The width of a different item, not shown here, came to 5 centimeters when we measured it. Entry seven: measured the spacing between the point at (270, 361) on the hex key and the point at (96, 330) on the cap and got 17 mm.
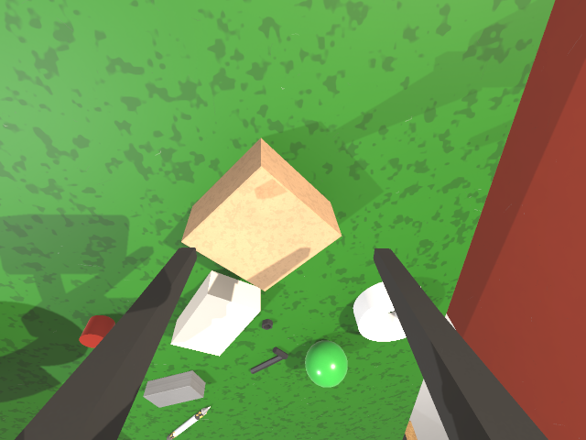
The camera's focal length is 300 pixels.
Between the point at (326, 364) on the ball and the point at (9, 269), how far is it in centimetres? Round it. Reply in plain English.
Straight line: 27 centimeters.

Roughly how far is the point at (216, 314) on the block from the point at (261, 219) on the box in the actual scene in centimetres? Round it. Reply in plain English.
Approximately 11 centimeters.

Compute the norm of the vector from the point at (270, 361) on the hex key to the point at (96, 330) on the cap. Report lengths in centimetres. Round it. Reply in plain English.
It looks closer to 17 centimeters, so I'd double-check that 17 mm.

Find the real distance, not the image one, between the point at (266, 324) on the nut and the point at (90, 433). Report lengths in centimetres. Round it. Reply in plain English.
Estimated: 23 centimeters.

